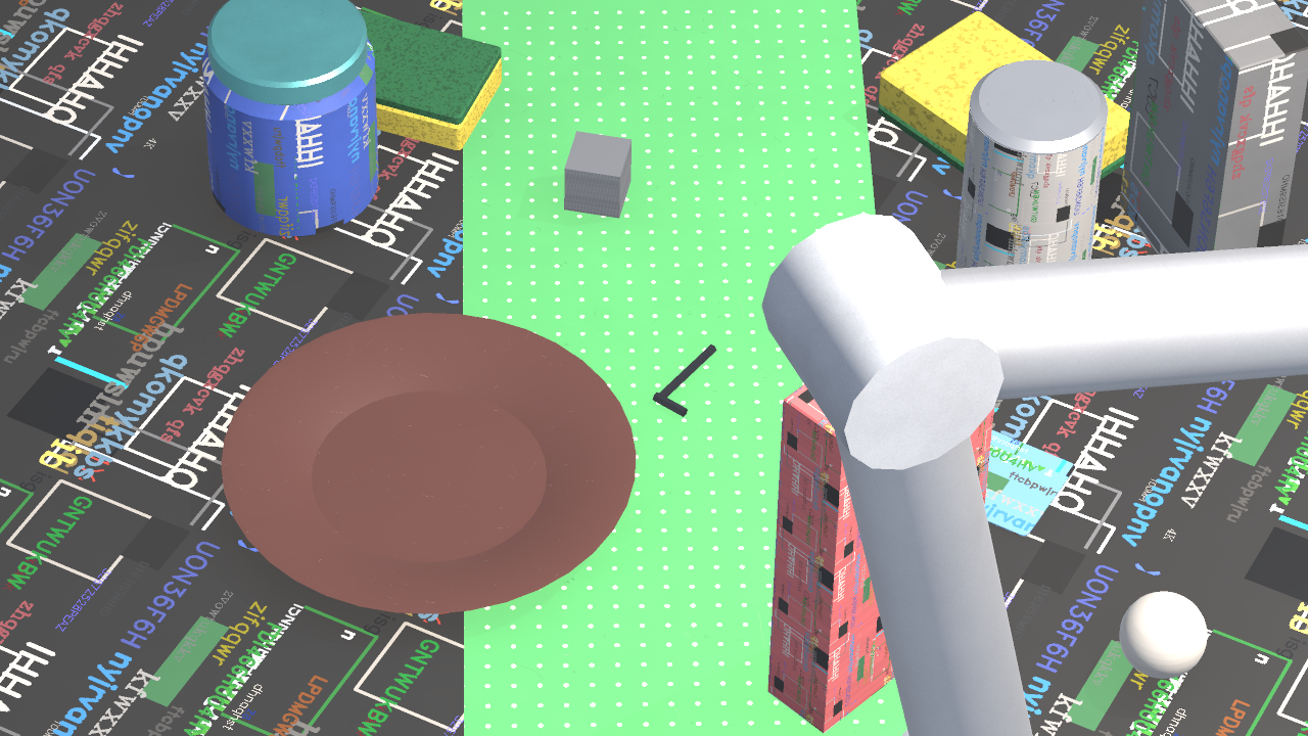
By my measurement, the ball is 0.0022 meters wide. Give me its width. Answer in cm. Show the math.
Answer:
0.0022 meters can't be right, so I'll go by the picture.
Depth ≈ 214.2 cm
Edge pixels: (1120, 634), (1206, 634)
Apparent size = 1206 - 1120 = 86 px
Focal length ≈ 4730 px
Physical size = depth × apparent size / focal length = 214.2 × 86 / 4730 = 3.9 cm
